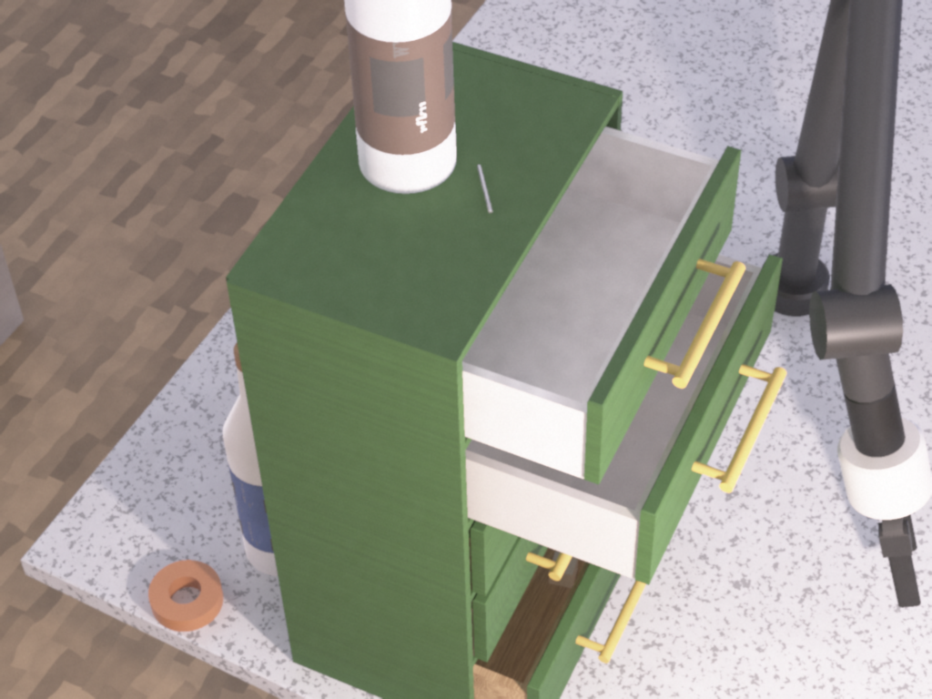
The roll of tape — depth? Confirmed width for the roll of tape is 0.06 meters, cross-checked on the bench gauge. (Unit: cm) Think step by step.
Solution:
Actual span ≈ 6.0 cm (given)
Edge pixels: (150, 604), (221, 586)
Apparent span = sqrt((221 - 150)^2 + (604 - 586)^2) = 73 px
Focal length ≈ 1860 px
Distance = focal length * actual span / apparent span = 1860 * 6.0 / 73 = 152.9 cm
